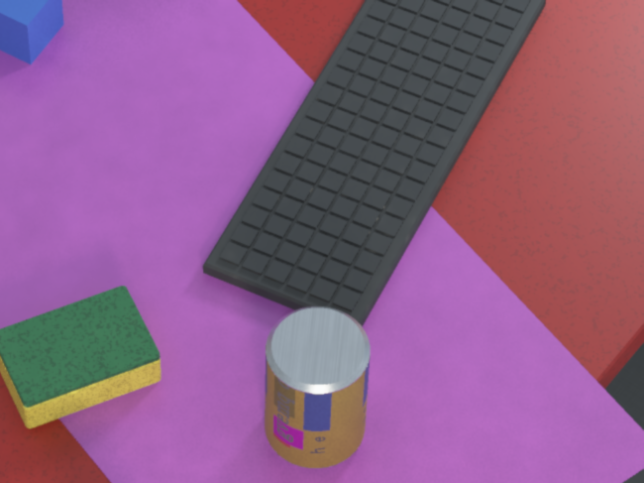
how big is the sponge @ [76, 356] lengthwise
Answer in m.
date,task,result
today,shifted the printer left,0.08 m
0.11 m.
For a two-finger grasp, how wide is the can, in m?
0.07 m.
